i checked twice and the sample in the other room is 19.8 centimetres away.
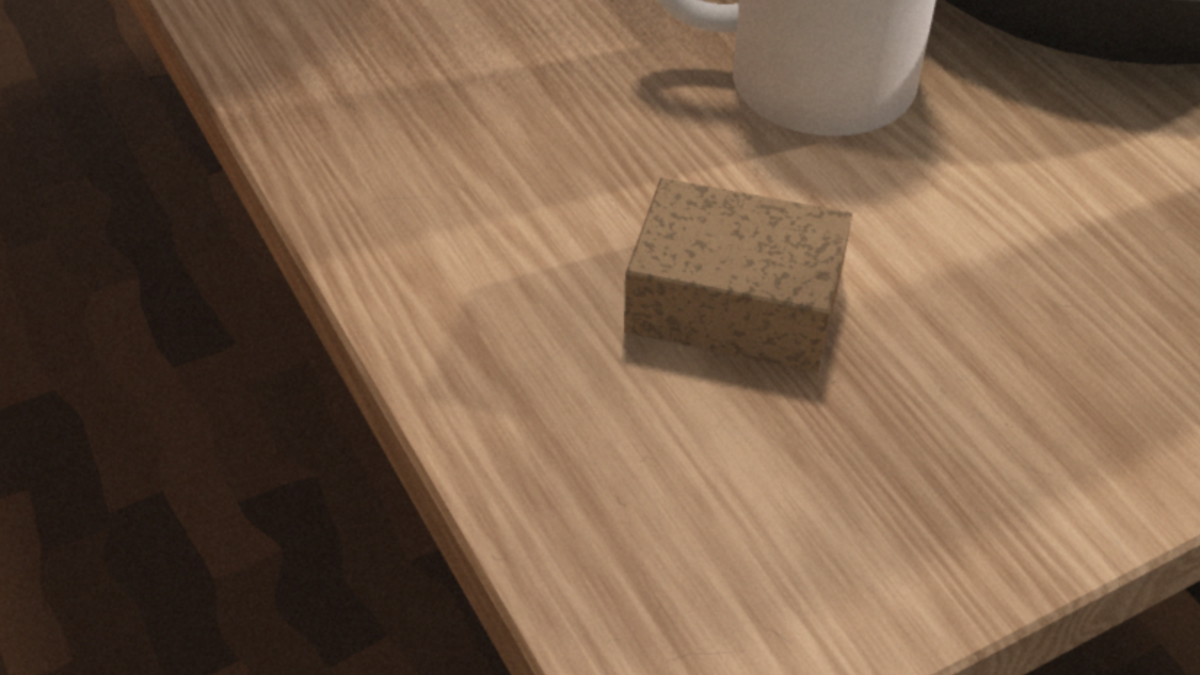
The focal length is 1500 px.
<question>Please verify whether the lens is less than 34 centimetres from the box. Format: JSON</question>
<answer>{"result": false}</answer>
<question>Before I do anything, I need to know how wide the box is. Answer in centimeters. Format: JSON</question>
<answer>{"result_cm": 6.2}</answer>
